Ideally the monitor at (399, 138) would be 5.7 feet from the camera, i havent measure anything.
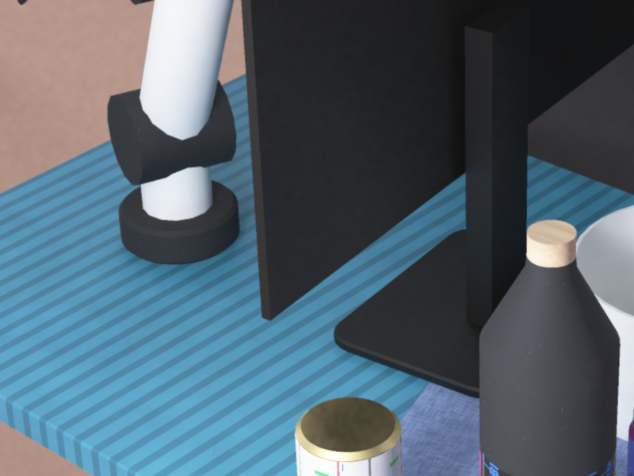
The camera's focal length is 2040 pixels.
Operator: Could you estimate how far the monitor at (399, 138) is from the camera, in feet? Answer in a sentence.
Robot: In camera coordinates, the monitor at (399, 138) has a depth of 5.1 feet.
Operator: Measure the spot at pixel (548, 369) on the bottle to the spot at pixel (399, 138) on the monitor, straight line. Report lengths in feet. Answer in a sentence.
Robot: Measured point to point, the spot at pixel (548, 369) on the bottle and the spot at pixel (399, 138) on the monitor are 1.1 feet apart.
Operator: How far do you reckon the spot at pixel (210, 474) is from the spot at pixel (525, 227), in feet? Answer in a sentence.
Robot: Going straight from the spot at pixel (210, 474) to the spot at pixel (525, 227) covers 1.1 feet.
